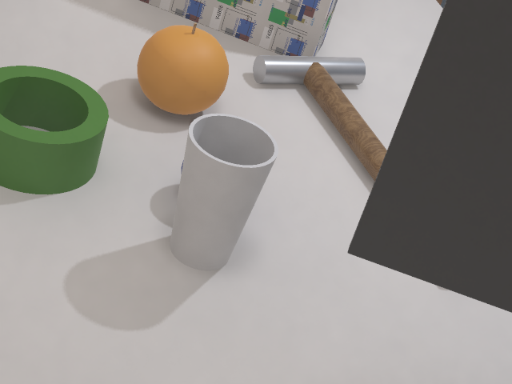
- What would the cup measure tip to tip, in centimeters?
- Approximately 11.7 cm.
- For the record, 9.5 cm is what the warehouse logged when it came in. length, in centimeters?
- 9.5 cm.
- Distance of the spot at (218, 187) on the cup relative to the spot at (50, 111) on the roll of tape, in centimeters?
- Approximately 16.7 cm.
